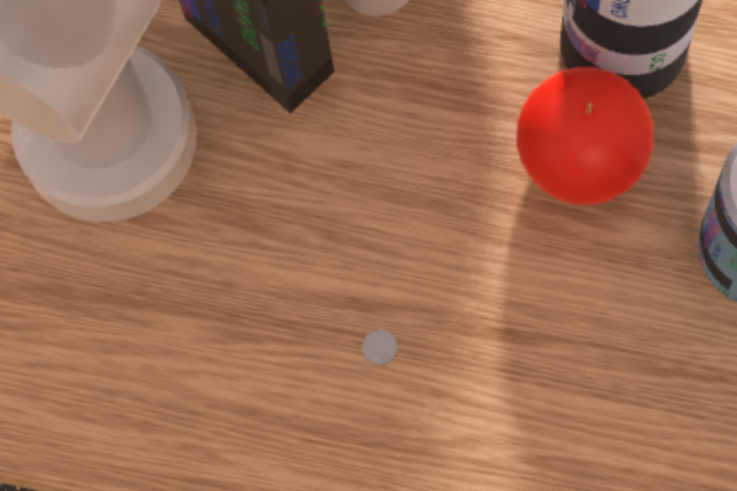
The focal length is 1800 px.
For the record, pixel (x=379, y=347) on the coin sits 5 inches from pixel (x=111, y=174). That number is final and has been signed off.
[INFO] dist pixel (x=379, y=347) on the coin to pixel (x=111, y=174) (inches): 5
